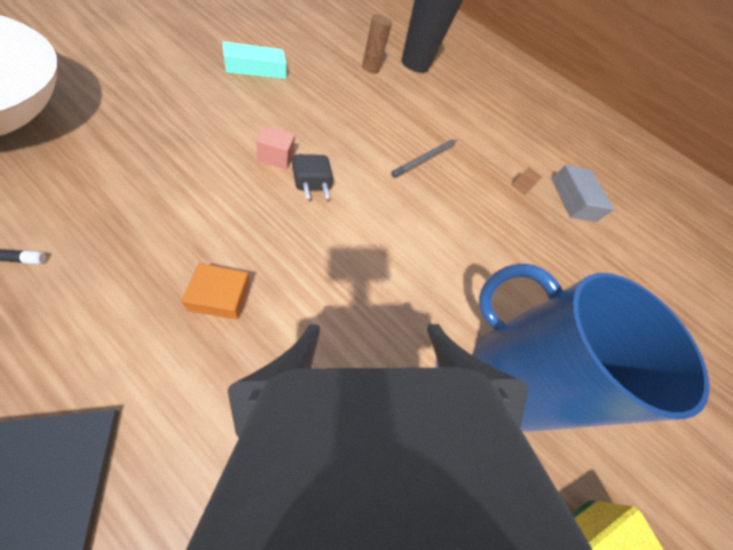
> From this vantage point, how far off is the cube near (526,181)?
15.3 in
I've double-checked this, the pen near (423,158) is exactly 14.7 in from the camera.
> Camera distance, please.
14.7 in
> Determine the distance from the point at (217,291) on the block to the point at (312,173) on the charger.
5.7 in
